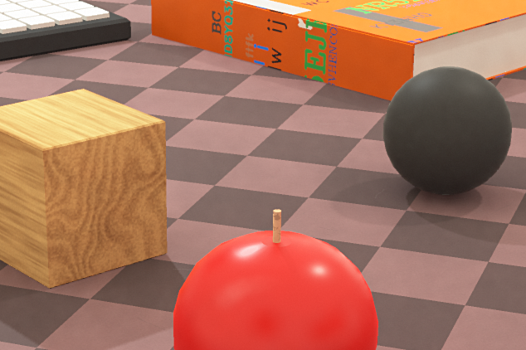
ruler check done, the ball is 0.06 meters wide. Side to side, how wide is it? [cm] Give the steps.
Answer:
True span = 6.0 cm (given)
There's nothing to calculate: the width is 6.0 cm.
